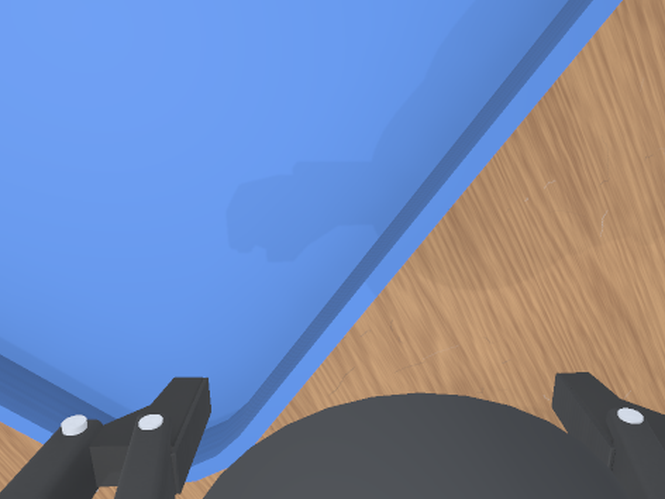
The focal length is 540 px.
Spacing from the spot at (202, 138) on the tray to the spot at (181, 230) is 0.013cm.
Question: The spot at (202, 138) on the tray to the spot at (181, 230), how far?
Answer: 0.013cm can't be right. It looks like about 3.1cm.

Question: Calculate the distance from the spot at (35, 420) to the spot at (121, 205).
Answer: 7.7cm

